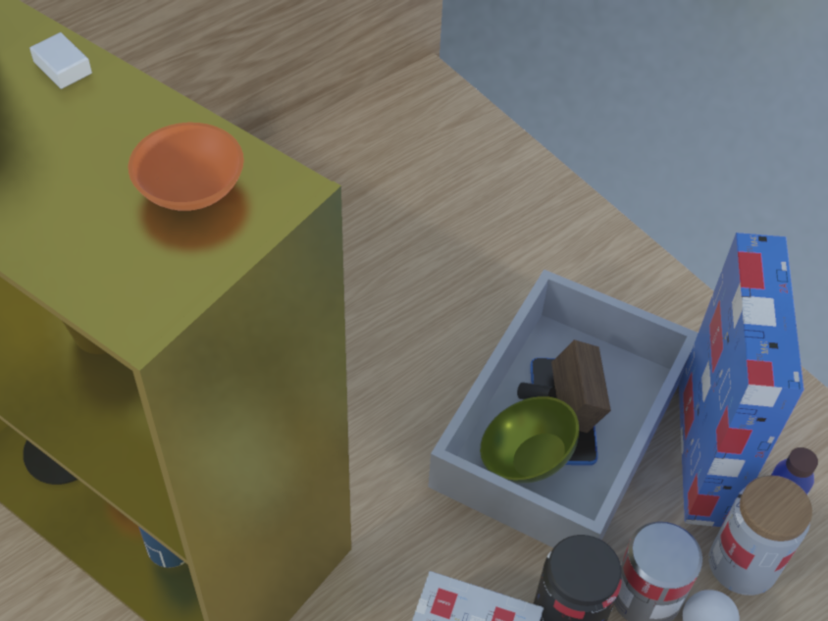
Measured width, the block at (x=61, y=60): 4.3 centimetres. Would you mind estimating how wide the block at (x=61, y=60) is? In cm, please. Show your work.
Actual size = 4.3 cm (your figure)
Answer: 4.3 cm
